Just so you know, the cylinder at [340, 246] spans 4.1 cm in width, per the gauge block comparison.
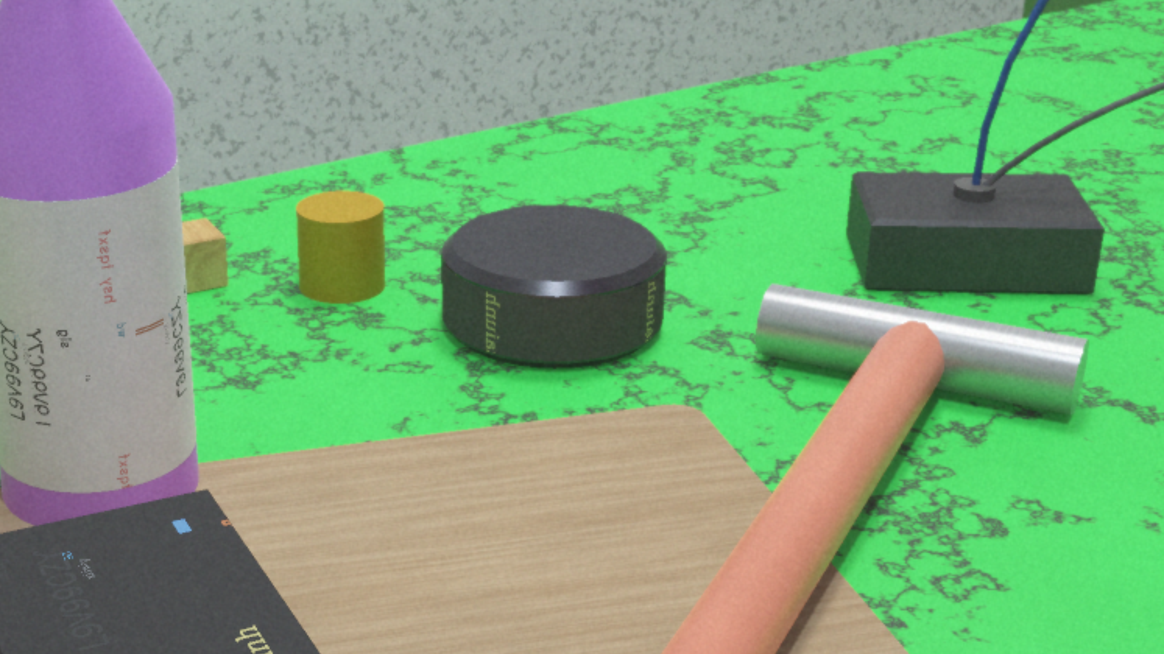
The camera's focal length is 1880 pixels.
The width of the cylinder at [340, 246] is 4.1 cm.
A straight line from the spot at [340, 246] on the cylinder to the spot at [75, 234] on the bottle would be 24.9 cm long.
